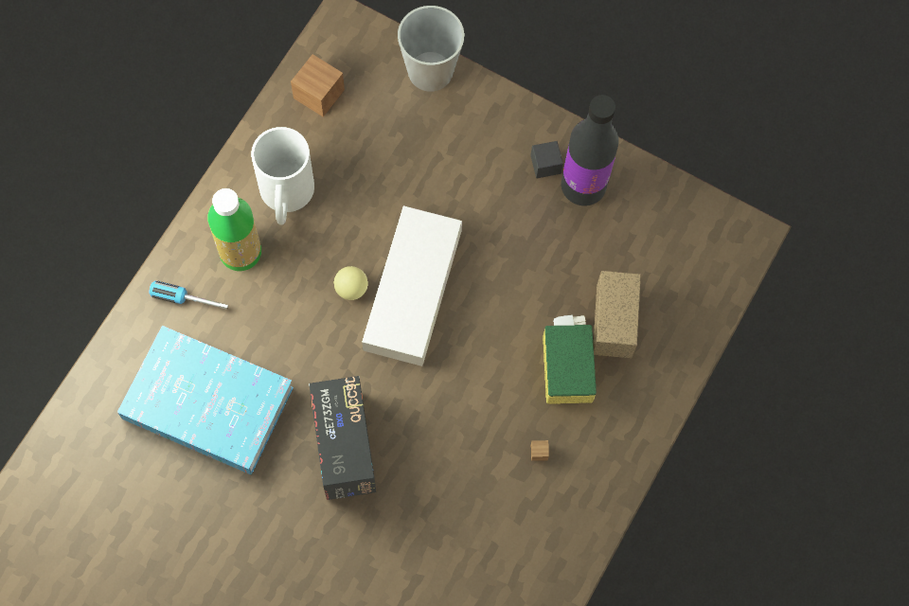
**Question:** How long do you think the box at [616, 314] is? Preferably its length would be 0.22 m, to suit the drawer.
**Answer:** about 0.11 m

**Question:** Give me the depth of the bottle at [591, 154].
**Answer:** about 1.96 m

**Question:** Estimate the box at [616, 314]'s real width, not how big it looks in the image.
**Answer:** about 0.05 m

